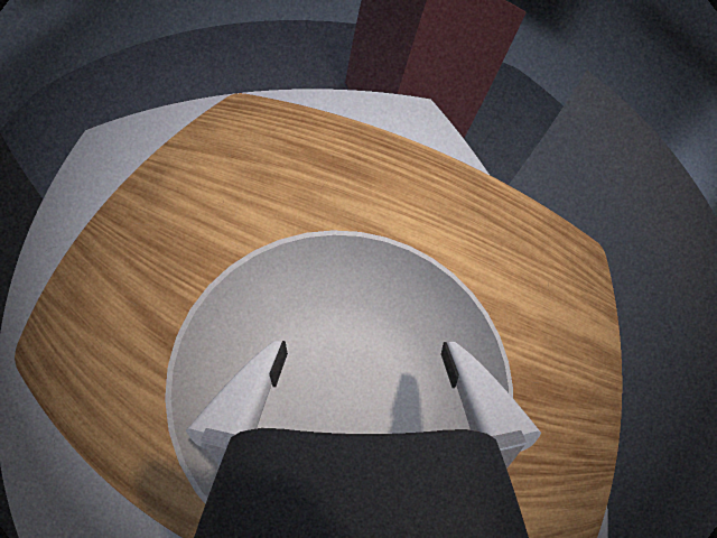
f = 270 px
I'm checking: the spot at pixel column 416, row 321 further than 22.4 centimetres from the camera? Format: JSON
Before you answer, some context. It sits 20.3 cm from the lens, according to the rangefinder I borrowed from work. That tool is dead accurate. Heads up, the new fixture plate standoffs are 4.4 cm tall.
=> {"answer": false}
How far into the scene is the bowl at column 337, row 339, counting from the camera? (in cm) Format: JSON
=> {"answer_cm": 19.8}
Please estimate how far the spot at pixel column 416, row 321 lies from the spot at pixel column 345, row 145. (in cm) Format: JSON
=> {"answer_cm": 23.7}
